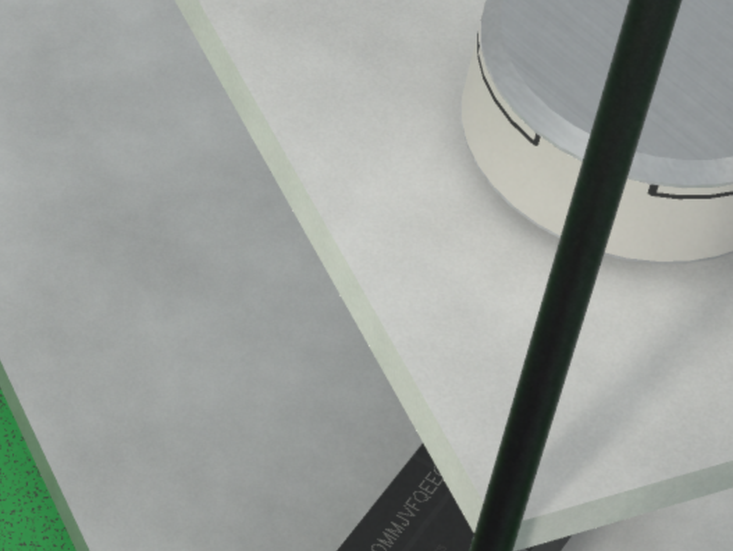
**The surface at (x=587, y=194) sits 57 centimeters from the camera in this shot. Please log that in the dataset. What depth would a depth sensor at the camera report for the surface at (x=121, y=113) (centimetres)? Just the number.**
106.1

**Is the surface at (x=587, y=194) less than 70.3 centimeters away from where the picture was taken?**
Yes

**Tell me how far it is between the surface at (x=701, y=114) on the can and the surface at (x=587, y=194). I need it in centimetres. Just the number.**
13.3

